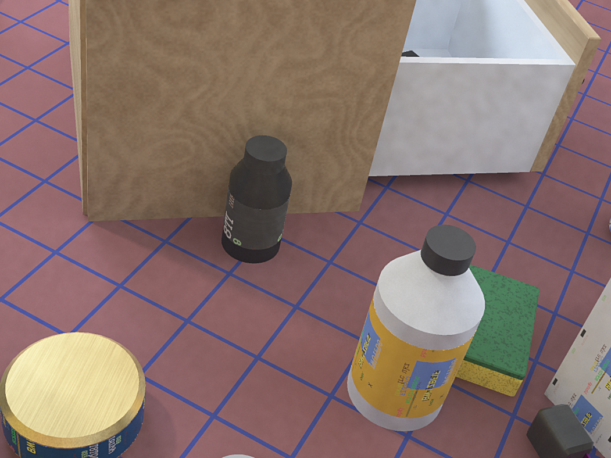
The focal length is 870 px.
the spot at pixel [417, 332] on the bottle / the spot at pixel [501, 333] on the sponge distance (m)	0.133
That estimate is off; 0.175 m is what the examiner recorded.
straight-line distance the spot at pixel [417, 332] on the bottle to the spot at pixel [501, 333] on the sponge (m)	0.175
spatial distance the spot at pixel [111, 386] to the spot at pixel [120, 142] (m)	0.25
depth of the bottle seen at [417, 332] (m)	0.672
